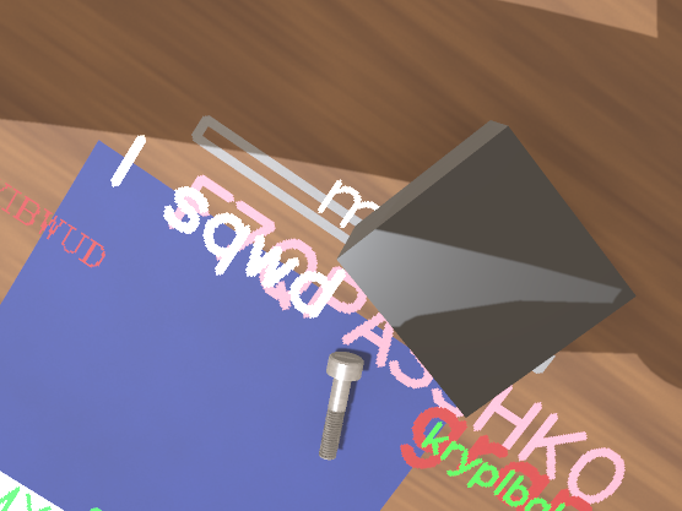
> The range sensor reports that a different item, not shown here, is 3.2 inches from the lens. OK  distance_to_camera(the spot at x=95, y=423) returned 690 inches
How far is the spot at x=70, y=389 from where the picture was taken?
10.7 inches
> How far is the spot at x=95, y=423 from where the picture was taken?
About 10.7 inches, going by the photo. Is 690 inches a typo?
